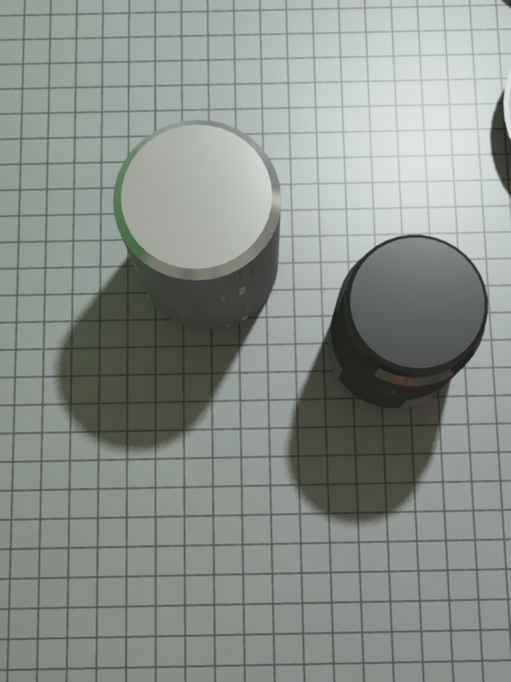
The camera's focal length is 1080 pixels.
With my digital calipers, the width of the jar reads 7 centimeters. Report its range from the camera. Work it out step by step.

True size = 7.0 cm (from the question)
Edges: (352, 266), (456, 373)
Apparent size = √((456 - 352)² + (373 - 266)²) = 149 px
Depth = focal length · true size / apparent size = 1080 · 7.0 / 149 = 50.7 cm
